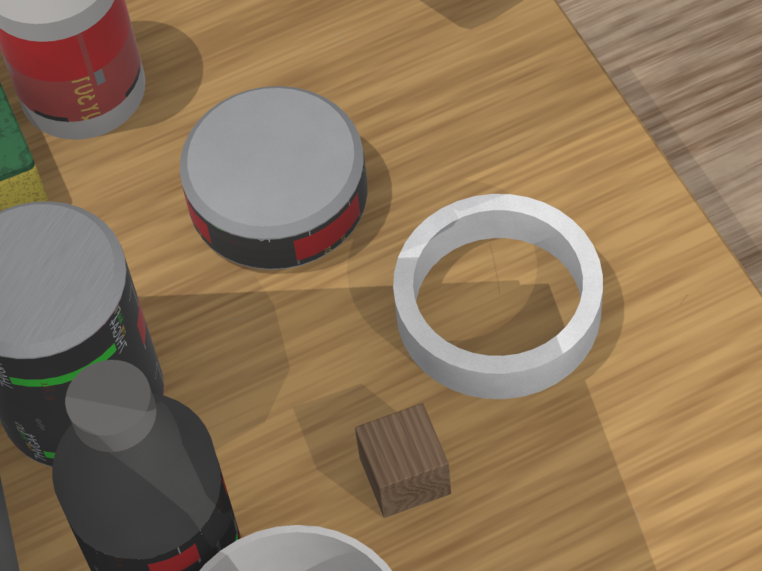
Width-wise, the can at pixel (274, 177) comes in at 8.3 centimeters.
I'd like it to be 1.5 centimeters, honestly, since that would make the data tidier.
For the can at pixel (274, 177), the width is 8.3 centimeters.
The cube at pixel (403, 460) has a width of 3.4 centimeters.
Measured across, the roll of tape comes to 9.2 centimeters.
